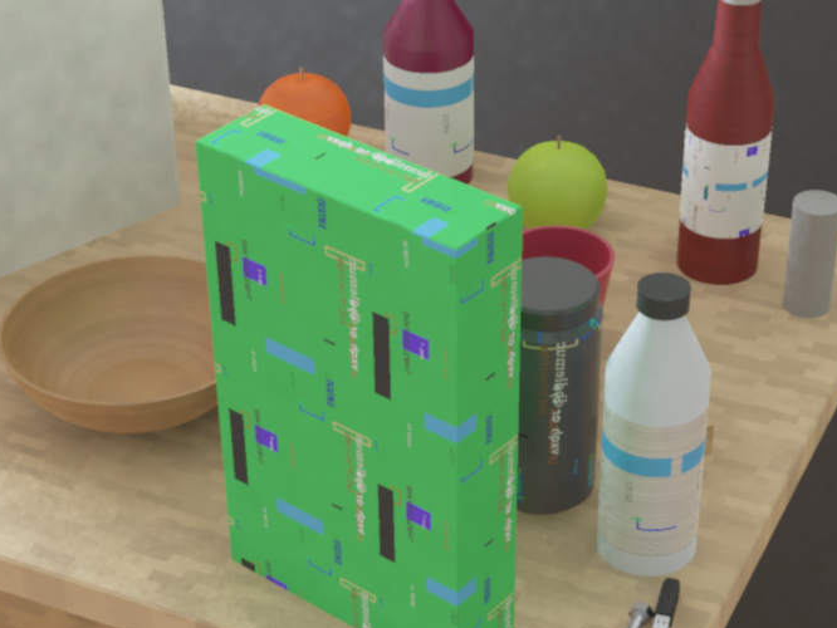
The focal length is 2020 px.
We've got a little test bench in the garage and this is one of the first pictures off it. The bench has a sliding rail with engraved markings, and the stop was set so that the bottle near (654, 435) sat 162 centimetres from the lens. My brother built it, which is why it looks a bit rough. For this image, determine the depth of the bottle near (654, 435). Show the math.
Distance from the camera = 162.0 cm (as stated)
Answer: 162.0 cm
